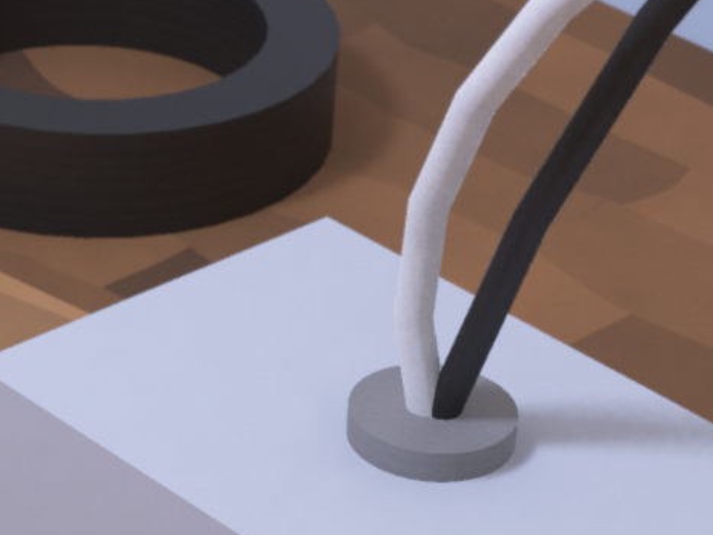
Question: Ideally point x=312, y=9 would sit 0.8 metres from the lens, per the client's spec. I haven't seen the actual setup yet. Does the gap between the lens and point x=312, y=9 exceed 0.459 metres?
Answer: yes

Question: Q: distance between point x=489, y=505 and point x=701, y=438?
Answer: around 0.04 metres

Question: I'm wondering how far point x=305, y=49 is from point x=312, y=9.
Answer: around 0.021 metres

